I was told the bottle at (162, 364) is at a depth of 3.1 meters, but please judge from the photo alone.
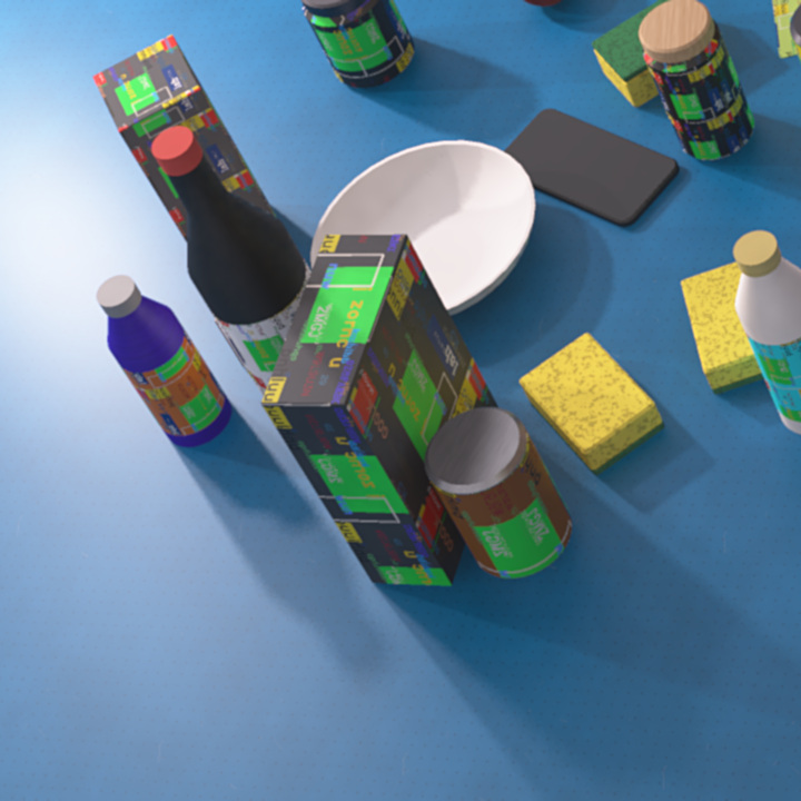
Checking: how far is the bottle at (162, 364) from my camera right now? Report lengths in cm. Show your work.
Real size ≈ 5.4 cm
Edges: (129, 379), (191, 339)
Size in pixels = √((191 - 129)² + (379 - 339)²) = 74 px
Focal length ≈ 3130 px
Distance = focal length · real size / size in pixels = 3130 · 5.4 / 74 = 228.4 cm
